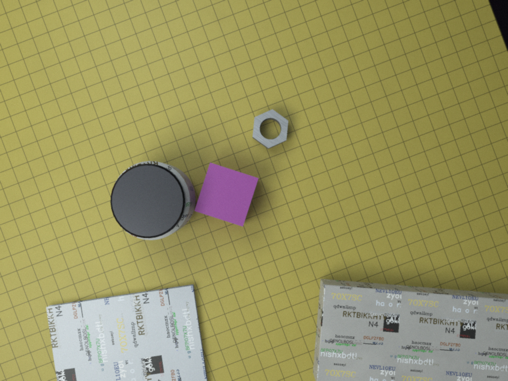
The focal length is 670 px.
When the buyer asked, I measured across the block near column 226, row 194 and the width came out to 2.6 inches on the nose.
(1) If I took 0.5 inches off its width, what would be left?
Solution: 2.1 inches
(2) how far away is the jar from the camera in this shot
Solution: 33 inches
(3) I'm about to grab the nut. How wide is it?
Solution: 2.1 inches
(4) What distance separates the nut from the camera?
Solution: 36.6 inches
